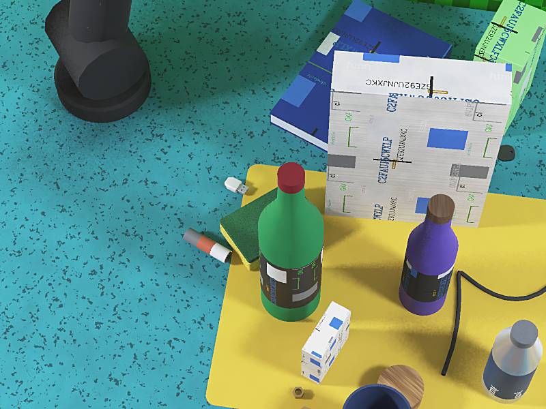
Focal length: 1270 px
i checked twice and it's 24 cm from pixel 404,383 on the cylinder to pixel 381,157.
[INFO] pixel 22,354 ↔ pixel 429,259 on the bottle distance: 46 cm
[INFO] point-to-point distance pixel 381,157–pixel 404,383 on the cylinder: 24 cm
